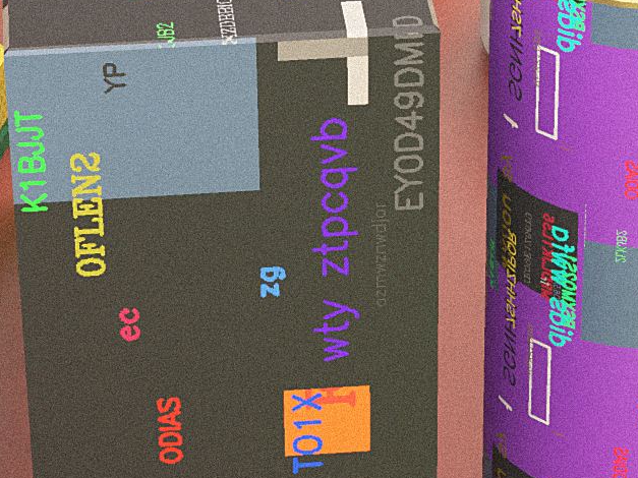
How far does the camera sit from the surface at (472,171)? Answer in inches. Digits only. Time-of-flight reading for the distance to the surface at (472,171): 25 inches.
25

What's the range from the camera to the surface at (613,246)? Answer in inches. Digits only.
18

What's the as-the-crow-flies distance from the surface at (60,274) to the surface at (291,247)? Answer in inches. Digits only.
1

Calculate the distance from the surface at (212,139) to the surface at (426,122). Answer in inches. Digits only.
1

